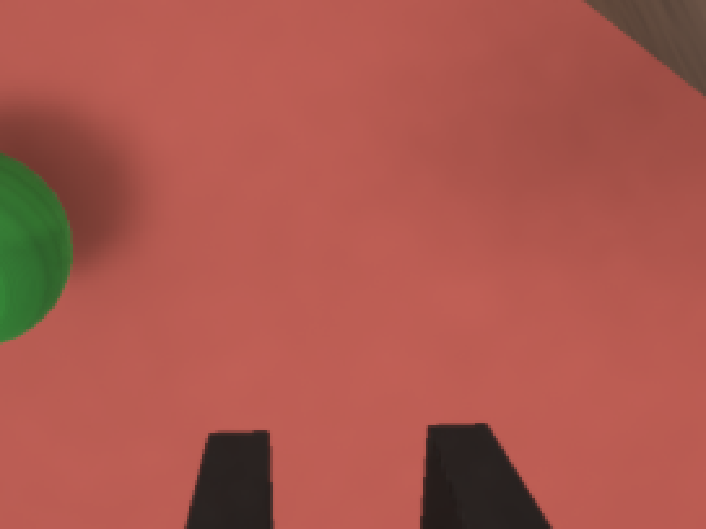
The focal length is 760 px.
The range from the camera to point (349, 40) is 16.6 cm.
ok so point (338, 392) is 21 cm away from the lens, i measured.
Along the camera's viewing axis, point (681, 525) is 24.9 cm out.
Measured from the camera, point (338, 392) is 21 cm away.
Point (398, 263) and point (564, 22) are 6.6 cm apart.
